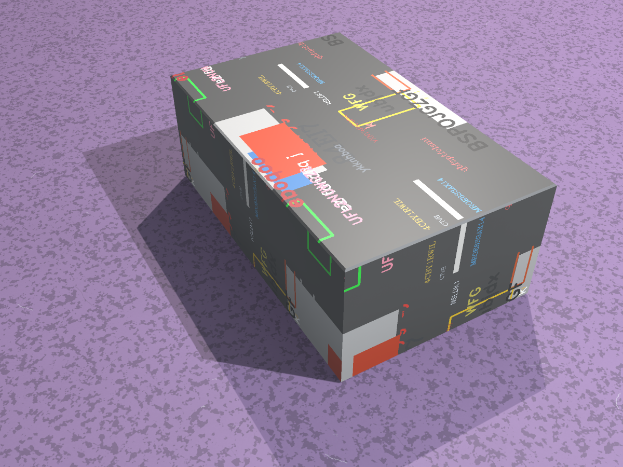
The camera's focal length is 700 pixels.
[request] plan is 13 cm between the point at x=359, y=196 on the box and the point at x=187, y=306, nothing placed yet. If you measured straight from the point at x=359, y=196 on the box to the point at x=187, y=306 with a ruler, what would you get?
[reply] 9.8 cm or so.
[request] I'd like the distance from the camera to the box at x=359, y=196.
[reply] Somewhere near 27.7 cm.
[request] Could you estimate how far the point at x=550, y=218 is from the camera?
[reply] 36.5 cm or so.
